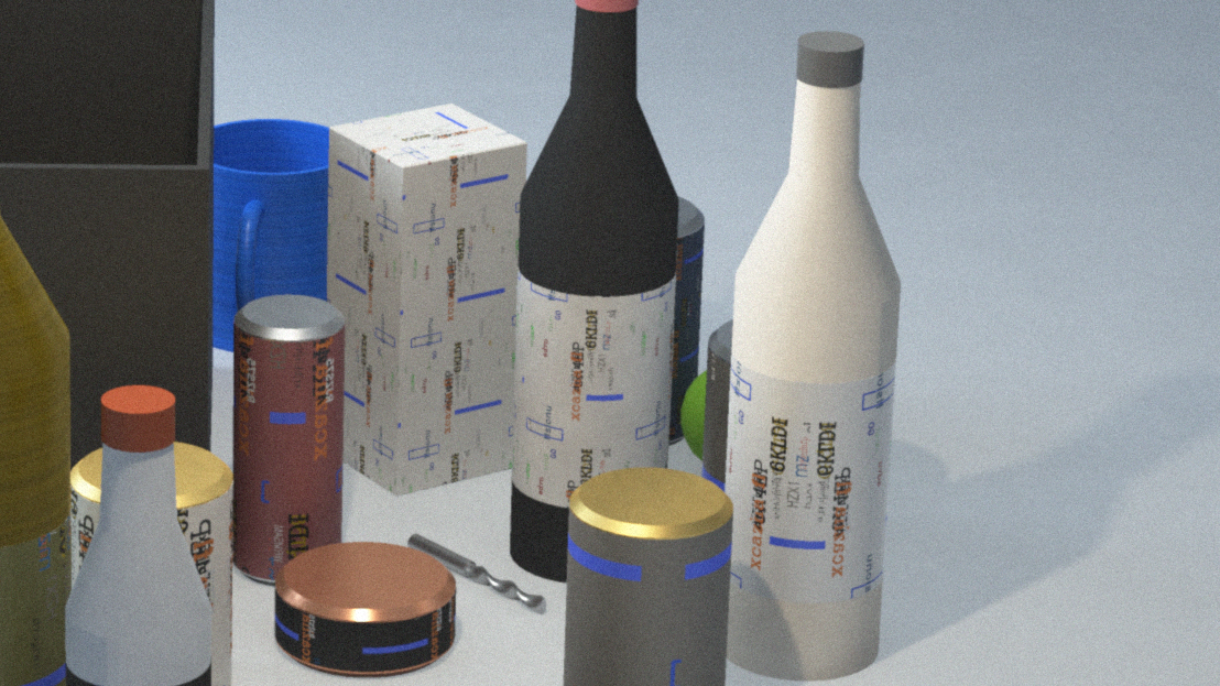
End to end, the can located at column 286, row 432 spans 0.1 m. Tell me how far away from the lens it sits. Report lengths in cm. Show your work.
Physical span ≈ 10.0 cm, as given
Endpoints: (287, 562), (289, 295)
Span in pixels = √((289 − 287)² + (562 − 295)²) = 267 px
Focal length ≈ 4970 px
Distance from the camera = focal length × physical span / span in pixels = 4970 × 10.0 / 267 = 186.1 cm
